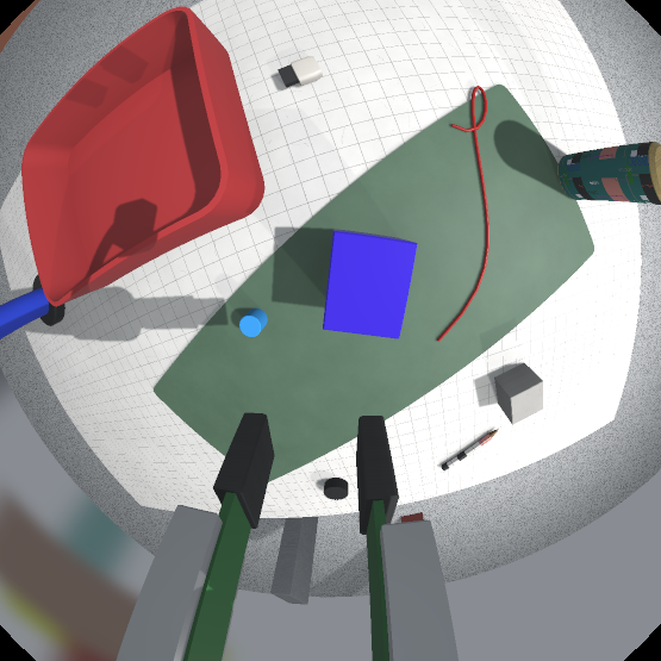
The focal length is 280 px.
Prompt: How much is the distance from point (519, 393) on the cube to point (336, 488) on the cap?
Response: 27.5 cm

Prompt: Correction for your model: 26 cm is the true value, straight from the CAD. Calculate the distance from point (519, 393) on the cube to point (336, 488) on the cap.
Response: 26 cm

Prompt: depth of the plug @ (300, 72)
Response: 16.2 cm

